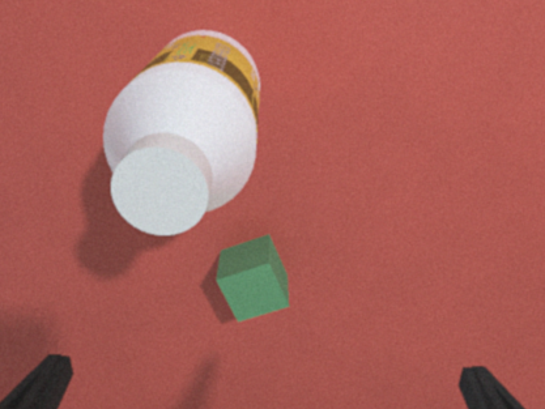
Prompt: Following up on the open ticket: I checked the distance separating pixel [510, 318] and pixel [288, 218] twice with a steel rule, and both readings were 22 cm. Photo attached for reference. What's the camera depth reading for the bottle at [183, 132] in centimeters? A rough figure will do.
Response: 22

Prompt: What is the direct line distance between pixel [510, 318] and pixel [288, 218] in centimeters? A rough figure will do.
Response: 22

